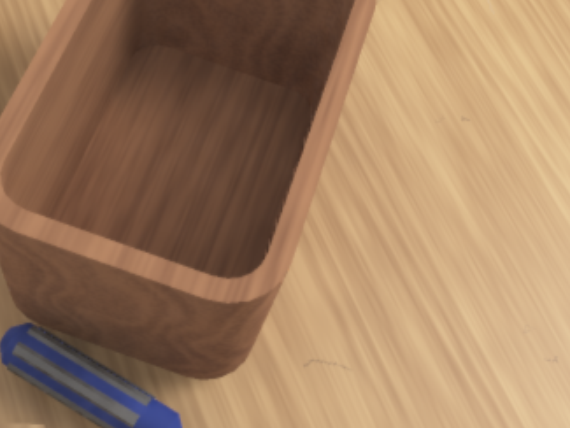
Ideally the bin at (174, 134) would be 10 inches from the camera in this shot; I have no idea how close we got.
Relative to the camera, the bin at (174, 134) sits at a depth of 8.9 inches.
